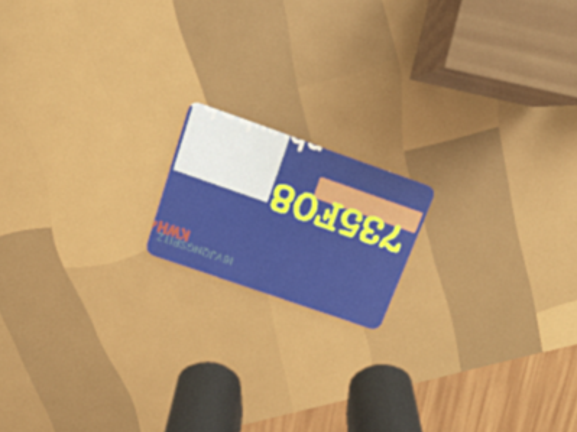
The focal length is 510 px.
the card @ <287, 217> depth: 0.17 m.
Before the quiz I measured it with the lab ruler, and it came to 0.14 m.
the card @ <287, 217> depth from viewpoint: 0.14 m.
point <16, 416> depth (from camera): 0.15 m.
